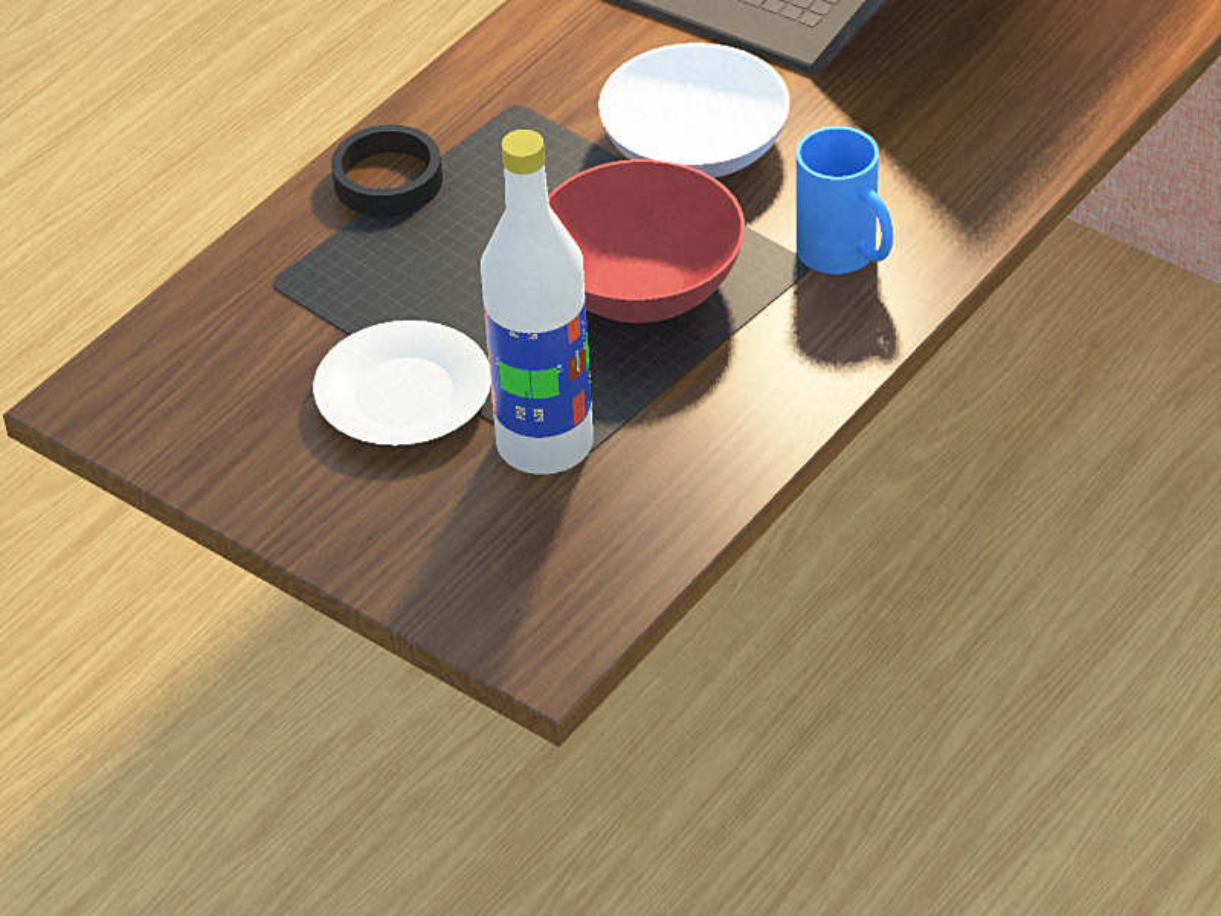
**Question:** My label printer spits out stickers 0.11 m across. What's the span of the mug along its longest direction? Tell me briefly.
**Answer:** It's about 0.12 m long.

